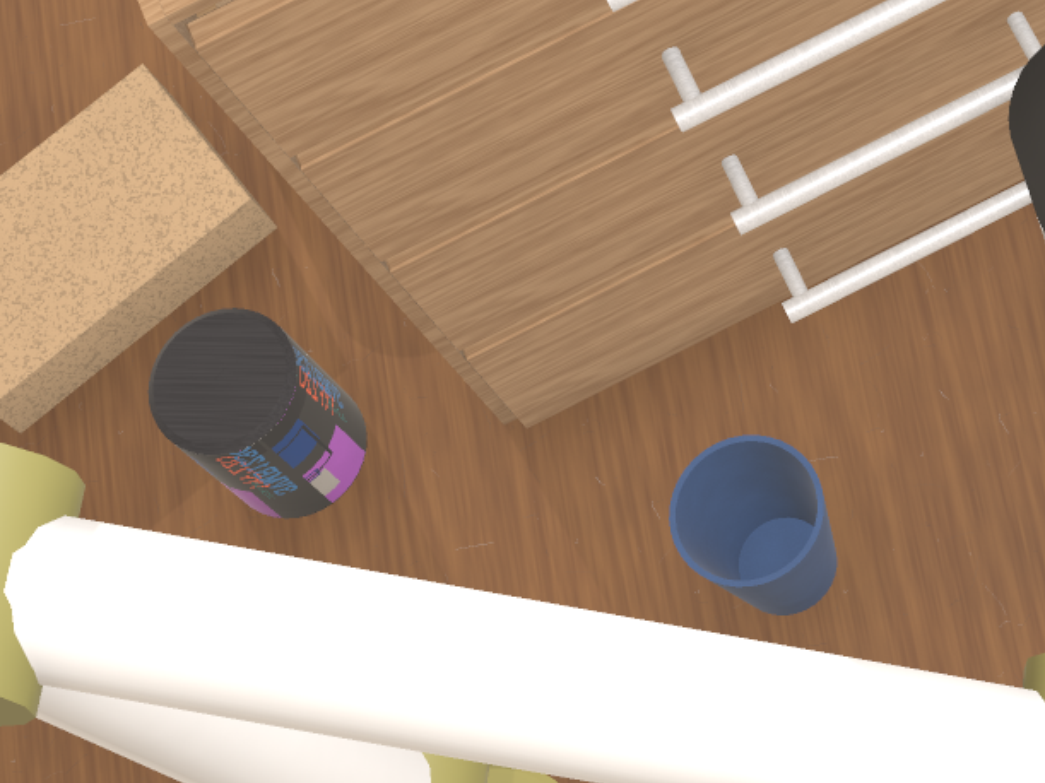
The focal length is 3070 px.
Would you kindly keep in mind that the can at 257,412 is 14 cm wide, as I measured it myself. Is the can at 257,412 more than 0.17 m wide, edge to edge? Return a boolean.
False
